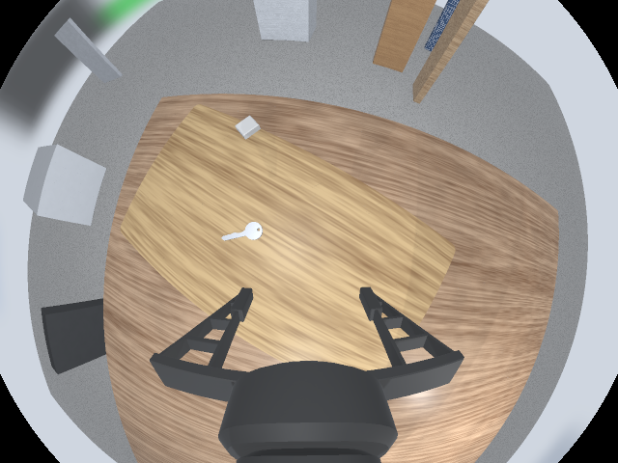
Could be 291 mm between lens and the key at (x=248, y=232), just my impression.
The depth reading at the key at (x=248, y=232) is 258 mm.
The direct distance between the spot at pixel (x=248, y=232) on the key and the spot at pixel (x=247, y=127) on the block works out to 148 mm.
